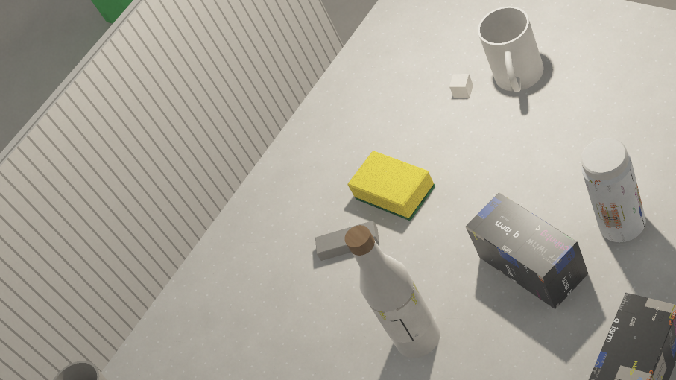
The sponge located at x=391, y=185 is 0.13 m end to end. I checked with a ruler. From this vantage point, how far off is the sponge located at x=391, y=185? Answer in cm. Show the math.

Physical size: about 13.0 cm (as stated)
Edges: (357, 171), (426, 198)
Size in the image = sqrt((426 - 357)^2 + (198 - 171)^2) = 74 px
Focal length: about 1150 px
Depth = focal length * physical size / size in the image = 1150 * 13.0 / 74 = 202.0 cm
